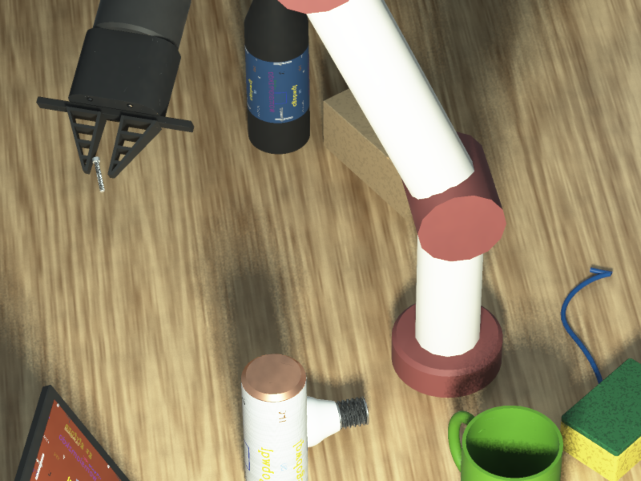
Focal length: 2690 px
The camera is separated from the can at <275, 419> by 2.2 m.
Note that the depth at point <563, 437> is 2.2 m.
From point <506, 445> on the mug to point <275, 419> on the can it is 0.2 m.
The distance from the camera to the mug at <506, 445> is 2.1 m.
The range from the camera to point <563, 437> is 2.2 m.
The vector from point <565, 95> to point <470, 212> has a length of 0.4 m.
